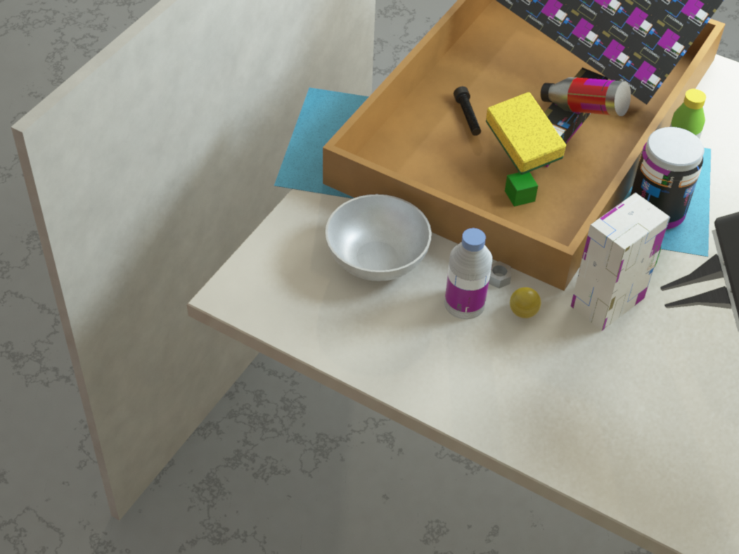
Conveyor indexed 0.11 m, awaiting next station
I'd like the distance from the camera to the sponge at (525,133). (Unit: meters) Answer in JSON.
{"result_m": 1.82}
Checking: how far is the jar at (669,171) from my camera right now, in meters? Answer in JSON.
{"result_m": 1.72}
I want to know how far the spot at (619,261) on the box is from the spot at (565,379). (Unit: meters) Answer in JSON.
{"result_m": 0.17}
